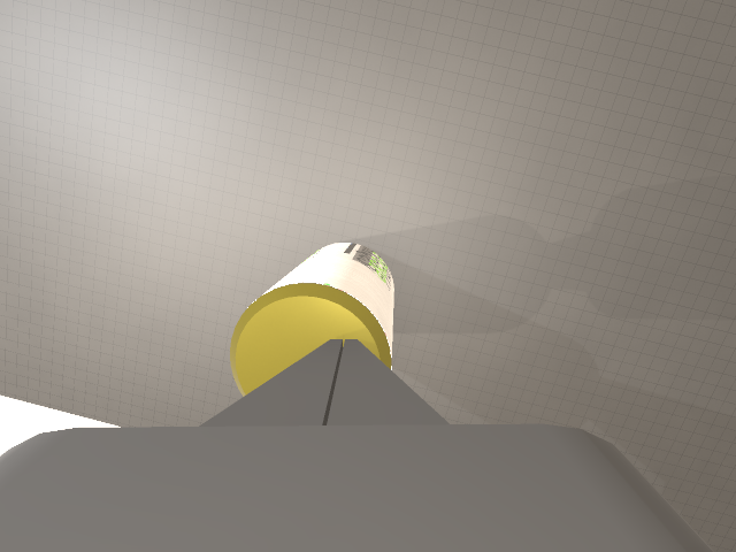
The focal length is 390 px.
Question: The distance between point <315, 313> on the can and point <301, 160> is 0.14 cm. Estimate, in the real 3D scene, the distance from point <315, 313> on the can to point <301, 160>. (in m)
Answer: Roughly 0.141 metres. The 0.14 cm figure must have the wrong number or unit.

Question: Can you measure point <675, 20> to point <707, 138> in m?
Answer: Approximately 0.071 metres.

